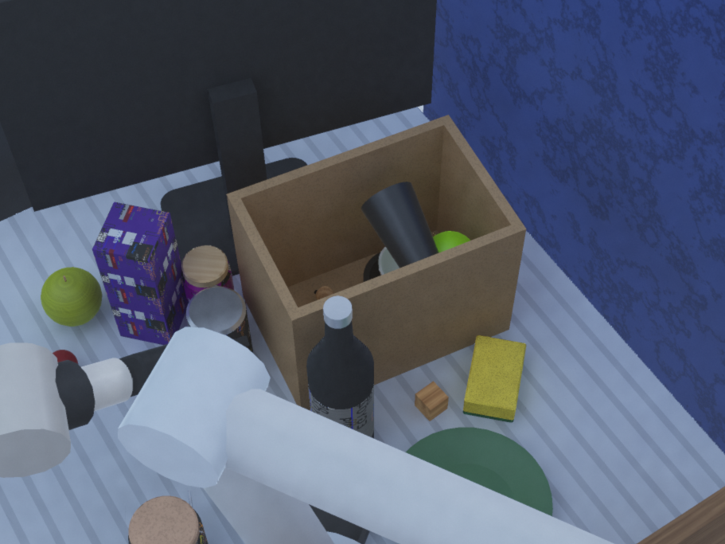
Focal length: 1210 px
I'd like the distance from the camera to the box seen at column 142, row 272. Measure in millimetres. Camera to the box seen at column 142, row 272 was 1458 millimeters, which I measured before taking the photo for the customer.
1458 mm
